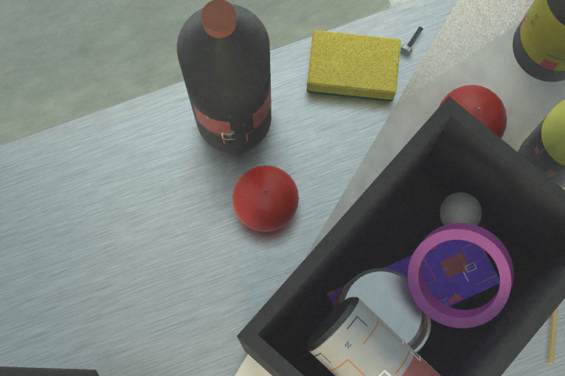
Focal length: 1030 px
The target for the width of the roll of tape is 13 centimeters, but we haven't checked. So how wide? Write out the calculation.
Depth ≈ 96.2 cm
Edges: (410, 258), (509, 291)
Size in the image = √((509 − 410)² + (291 − 258)²) = 104 px
Actual size = depth × size in the image ÷ focal length = 96.2 × 104 ÷ 1030 = 9.7 cm
